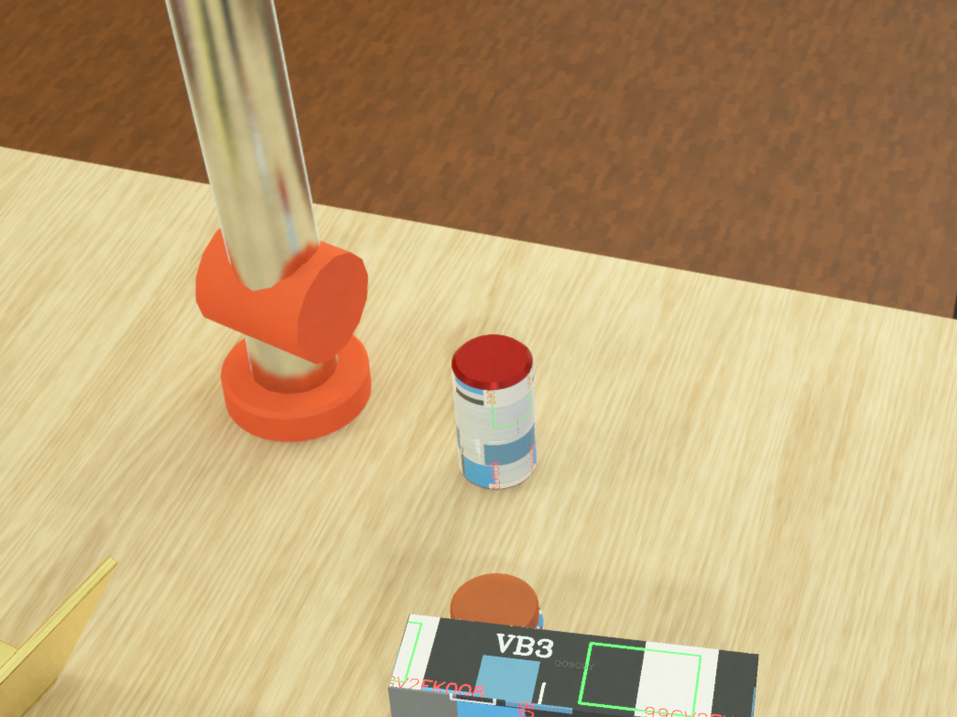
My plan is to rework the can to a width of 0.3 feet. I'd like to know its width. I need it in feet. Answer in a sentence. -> The width of the can is 0.2 feet.
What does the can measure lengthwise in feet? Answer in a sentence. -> The overall length of the can works out to 0.4 feet.
